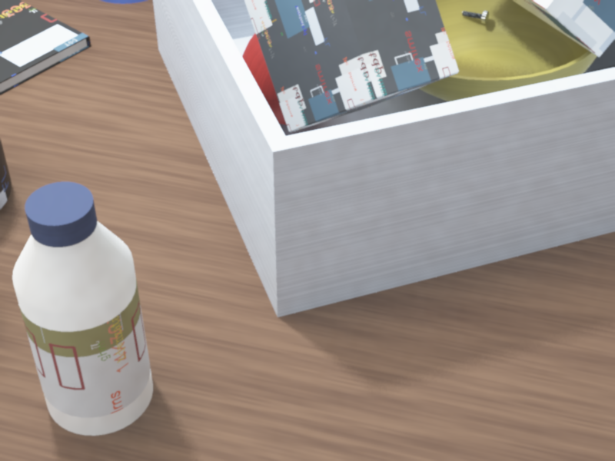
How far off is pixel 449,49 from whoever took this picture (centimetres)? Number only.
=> 59.6
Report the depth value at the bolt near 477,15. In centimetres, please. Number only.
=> 76.5
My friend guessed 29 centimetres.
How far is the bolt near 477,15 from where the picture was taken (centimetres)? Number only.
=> 76.5
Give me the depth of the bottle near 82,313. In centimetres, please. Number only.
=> 46
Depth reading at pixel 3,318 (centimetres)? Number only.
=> 58
